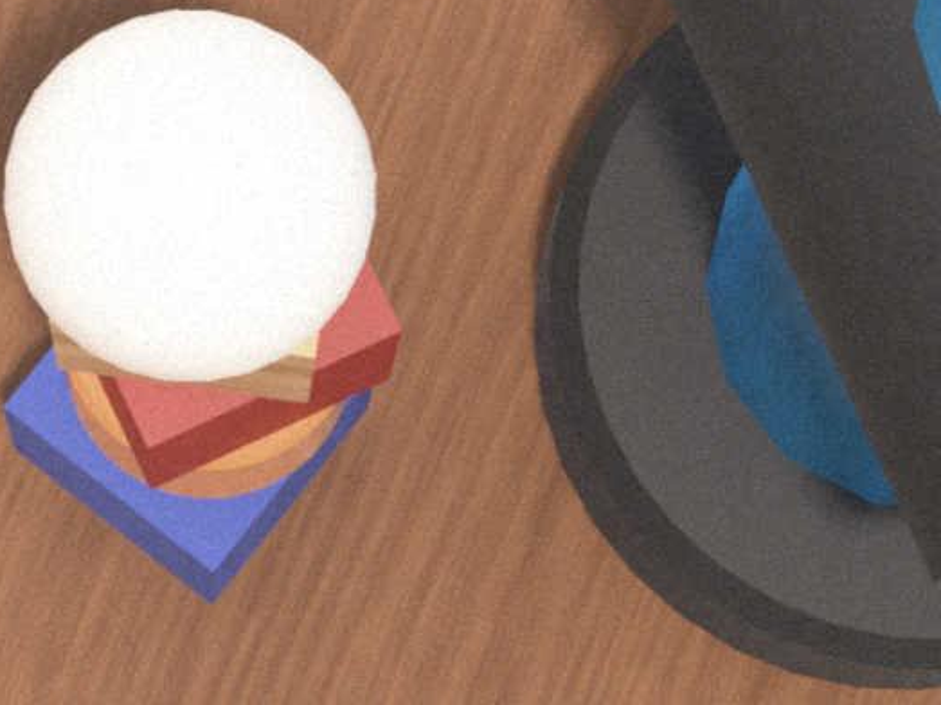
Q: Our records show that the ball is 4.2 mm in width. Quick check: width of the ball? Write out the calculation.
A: 4.2 mm can't be right, so I'll go by the picture.
Distance from the camera ≈ 47.4 cm
Endpoints: (6, 196), (375, 196)
Apparent size = 375 − 6 = 369 px
Focal length ≈ 4190 px
Actual size = distance from the camera × apparent size / focal length = 47.4 × 369 / 4190 = 4.2 cm
